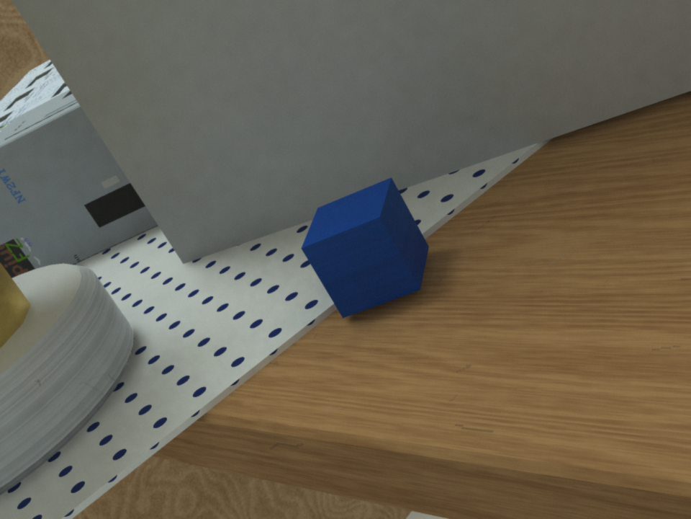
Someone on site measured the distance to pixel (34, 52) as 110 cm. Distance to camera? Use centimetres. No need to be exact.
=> 110 cm
